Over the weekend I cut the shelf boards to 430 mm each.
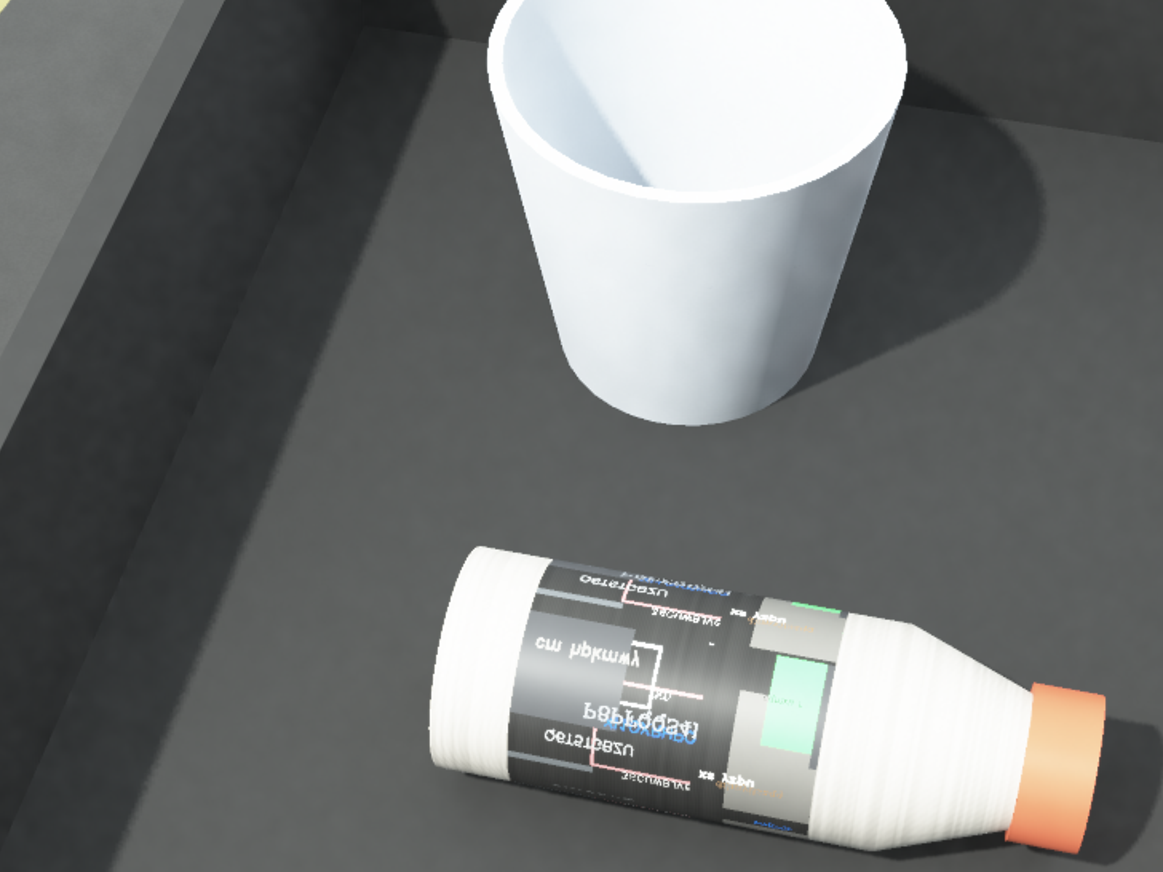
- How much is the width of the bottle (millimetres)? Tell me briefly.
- I'd put it at 42 mm.
